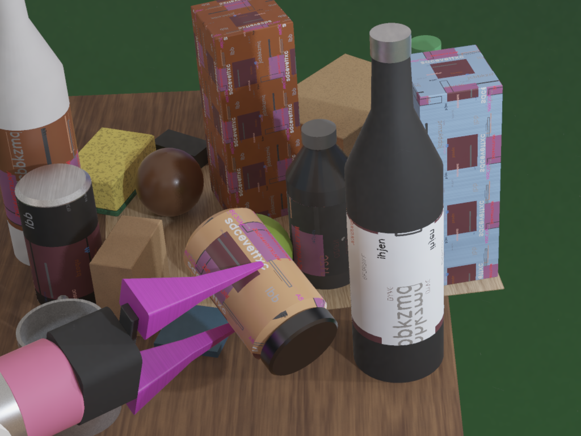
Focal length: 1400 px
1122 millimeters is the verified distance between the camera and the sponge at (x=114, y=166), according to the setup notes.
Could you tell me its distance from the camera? 1122 millimeters
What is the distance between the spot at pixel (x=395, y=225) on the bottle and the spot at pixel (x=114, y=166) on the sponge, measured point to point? 332 millimeters
